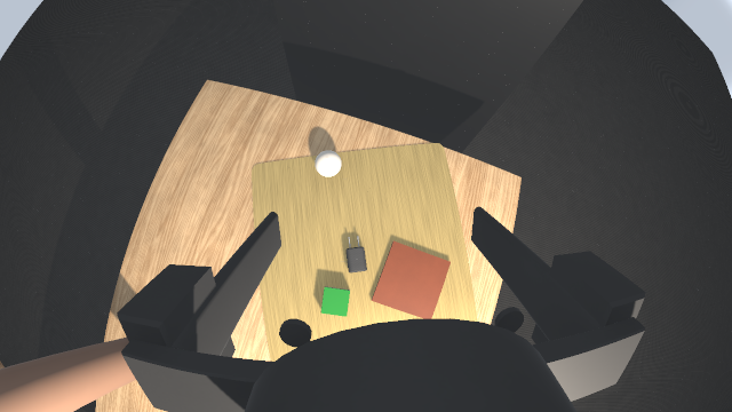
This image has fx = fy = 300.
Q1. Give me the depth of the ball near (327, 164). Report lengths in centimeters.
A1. 43.1

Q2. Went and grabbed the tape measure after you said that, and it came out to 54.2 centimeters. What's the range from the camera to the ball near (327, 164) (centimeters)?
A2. 54.2

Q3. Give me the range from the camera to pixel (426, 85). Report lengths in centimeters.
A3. 98.3

